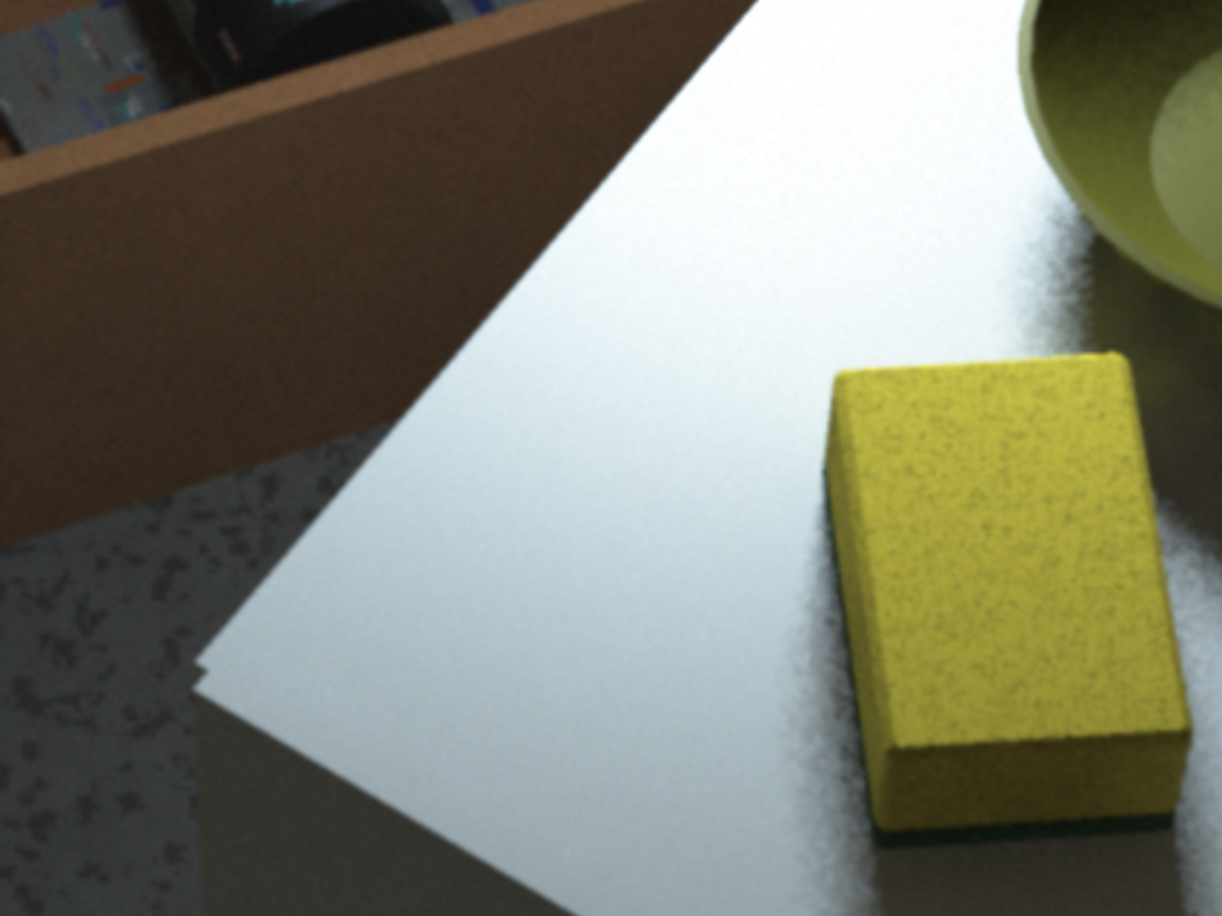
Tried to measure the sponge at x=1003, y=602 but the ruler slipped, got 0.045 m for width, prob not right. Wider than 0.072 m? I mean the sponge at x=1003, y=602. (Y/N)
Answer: N
